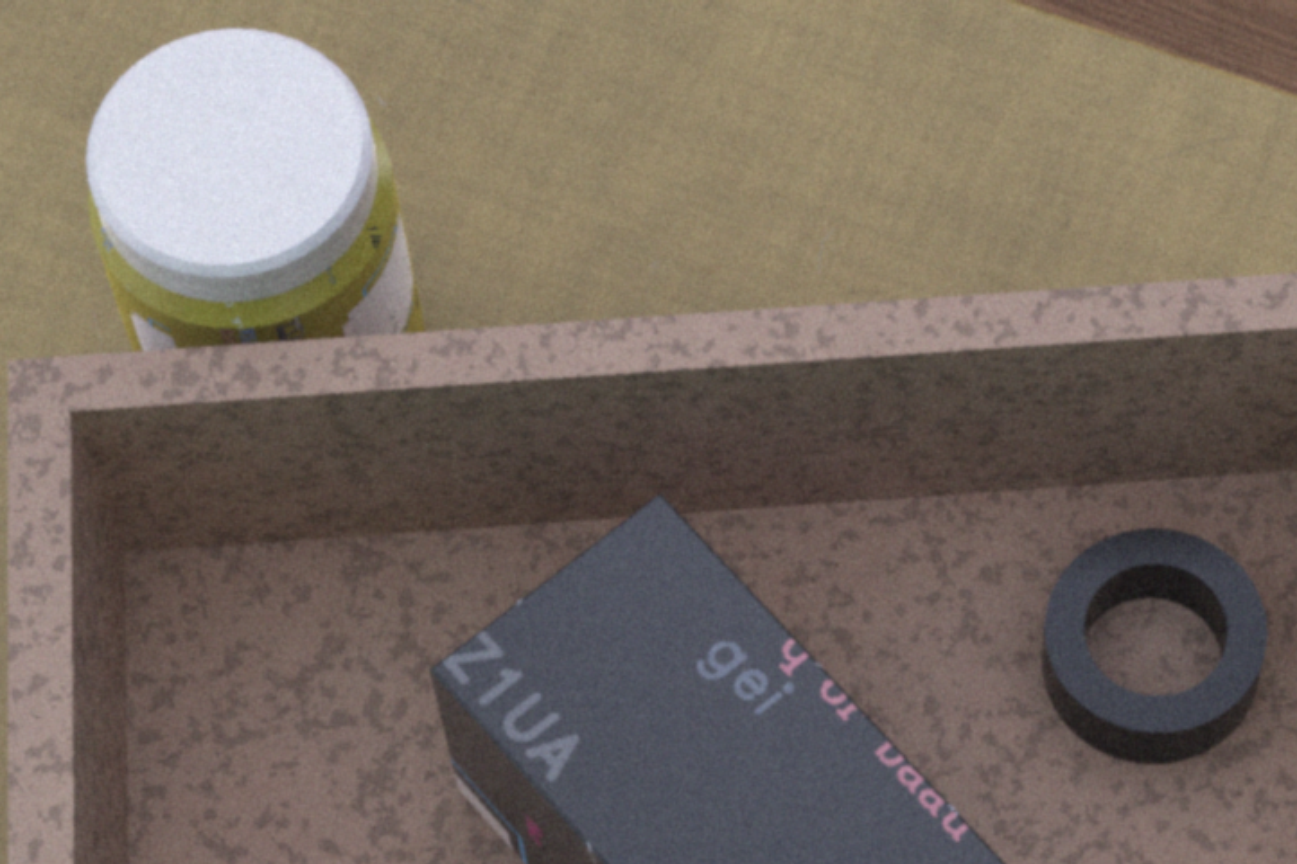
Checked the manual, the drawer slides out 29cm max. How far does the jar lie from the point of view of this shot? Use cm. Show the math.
True size ≈ 6.5 cm
Edges: (88, 196), (392, 176)
Apparent size = √((392 − 88)² + (196 − 176)²) = 305 px
Focal length ≈ 4350 px
Distance = focal length × true size ÷ apparent size = 4350 × 6.5 ÷ 305 = 92.7 cm
